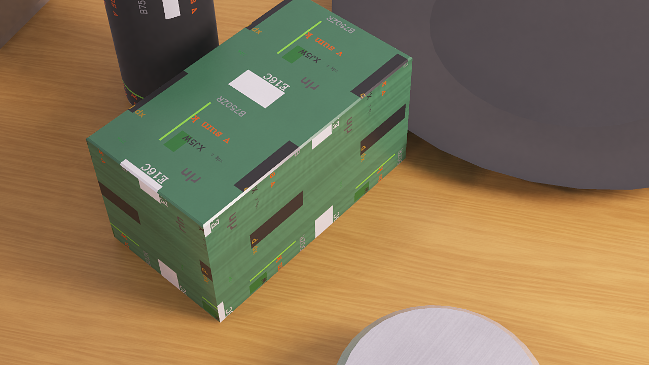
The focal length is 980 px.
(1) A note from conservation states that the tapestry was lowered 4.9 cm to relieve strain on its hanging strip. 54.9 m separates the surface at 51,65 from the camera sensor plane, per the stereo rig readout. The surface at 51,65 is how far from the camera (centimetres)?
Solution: Roughly 54.9 cm. The 54.9 m figure must have the wrong number or unit.
